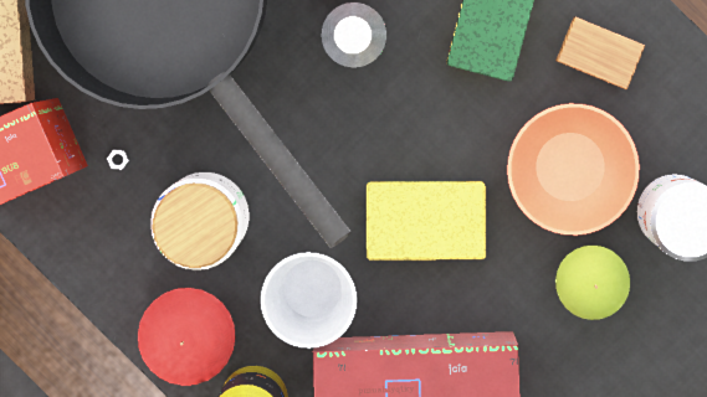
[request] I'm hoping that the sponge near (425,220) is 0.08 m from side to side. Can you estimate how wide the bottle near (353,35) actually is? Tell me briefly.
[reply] Width-wise, the bottle near (353,35) comes in at 0.05 m.
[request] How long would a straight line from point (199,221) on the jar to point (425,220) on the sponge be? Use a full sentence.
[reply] The segment joining point (199,221) on the jar and point (425,220) on the sponge has a length of 0.21 m.
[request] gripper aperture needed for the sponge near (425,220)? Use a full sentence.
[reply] The span of the sponge near (425,220) from edge to edge is 0.07 m.
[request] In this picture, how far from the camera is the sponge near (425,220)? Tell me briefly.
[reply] The depth of the sponge near (425,220) is 2.1 m.
